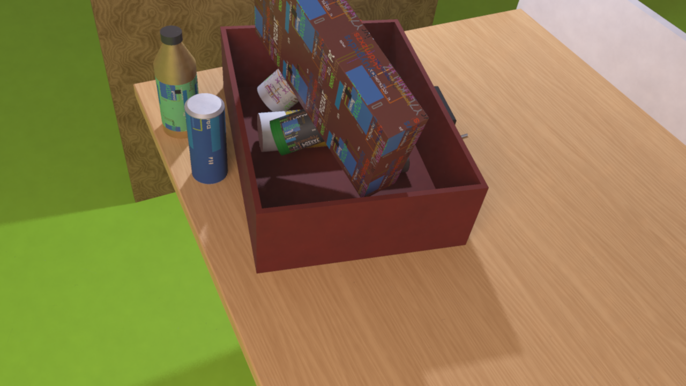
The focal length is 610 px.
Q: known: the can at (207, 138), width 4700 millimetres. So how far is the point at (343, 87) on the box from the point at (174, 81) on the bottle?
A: 316 millimetres
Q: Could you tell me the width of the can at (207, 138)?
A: That 4700 millimetres doesn't fit this picture. I'd estimate 52 millimetres.
